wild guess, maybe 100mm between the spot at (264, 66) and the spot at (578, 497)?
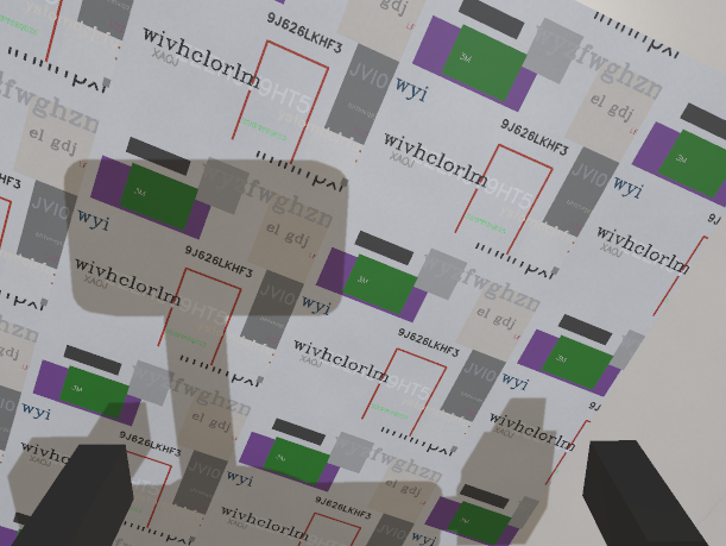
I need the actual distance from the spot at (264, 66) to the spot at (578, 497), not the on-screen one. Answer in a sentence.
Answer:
Between the spot at (264, 66) and the spot at (578, 497), the distance is 156mm.
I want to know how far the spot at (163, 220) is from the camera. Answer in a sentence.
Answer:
Seen from the camera, the spot at (163, 220) lies at a depth of 166mm.
